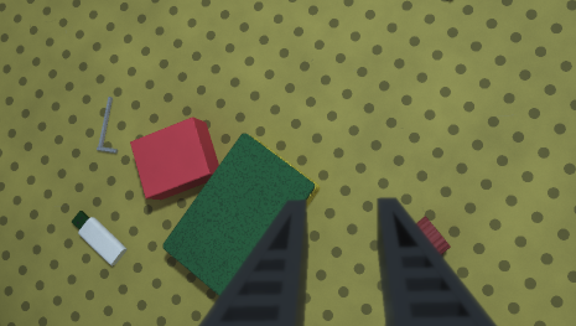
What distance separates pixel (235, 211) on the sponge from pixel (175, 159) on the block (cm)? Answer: Roughly 6.5 cm.
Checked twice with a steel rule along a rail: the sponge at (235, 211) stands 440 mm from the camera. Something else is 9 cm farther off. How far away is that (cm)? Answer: 53 cm.
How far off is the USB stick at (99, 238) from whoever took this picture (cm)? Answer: Roughly 48.7 cm.
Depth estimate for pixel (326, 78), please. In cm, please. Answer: Roughly 45.8 cm.
